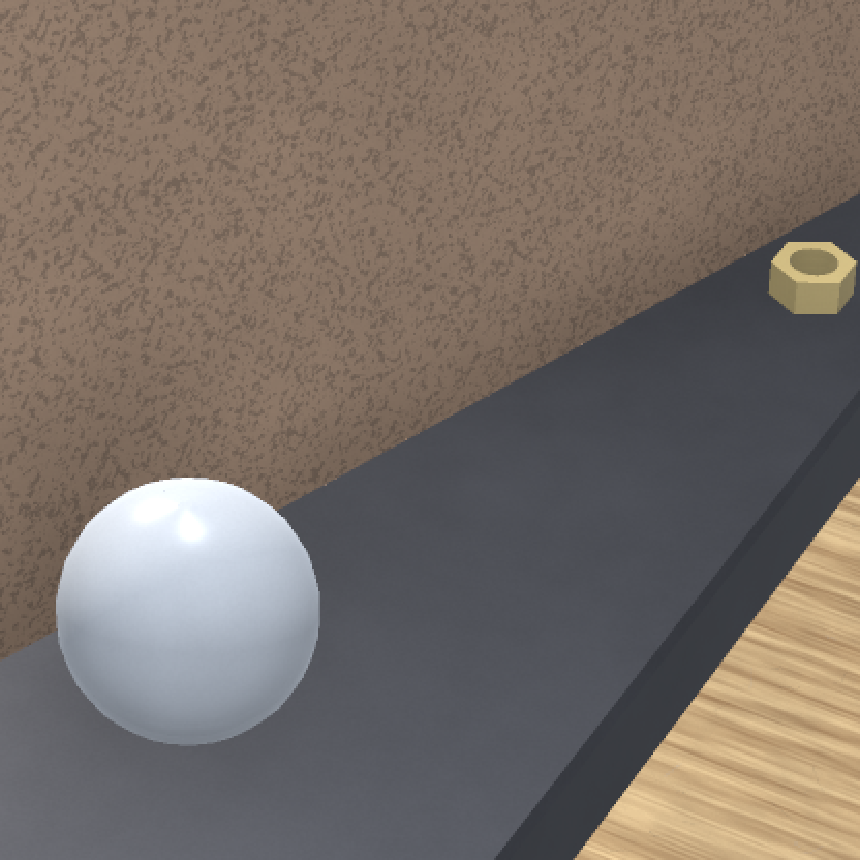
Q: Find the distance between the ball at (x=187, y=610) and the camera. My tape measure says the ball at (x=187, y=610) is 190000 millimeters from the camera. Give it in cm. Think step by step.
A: 190000 millimeters can't be right, so I'll go by the picture.
True span ~ 5.5 cm
Edge pixels: (94, 704), (281, 517)
Span in pixels = sqrt((281 - 94)**2 + (704 - 517)**2) = 264 px
Focal length ~ 3220 px
Depth = focal length * true span / span in pixels = 3220 * 5.5 / 264 = 67.1 cm
